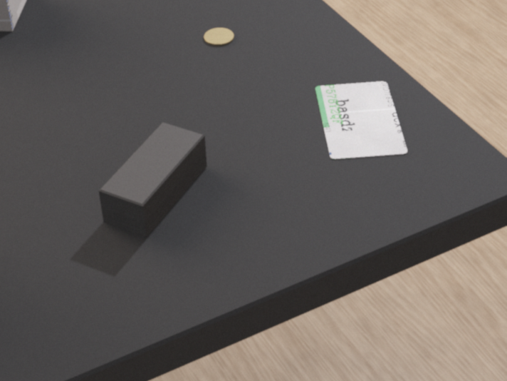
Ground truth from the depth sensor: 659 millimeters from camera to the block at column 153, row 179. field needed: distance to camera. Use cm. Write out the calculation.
Distance = 65.9 cm (from the question)
Answer: 65.9 cm
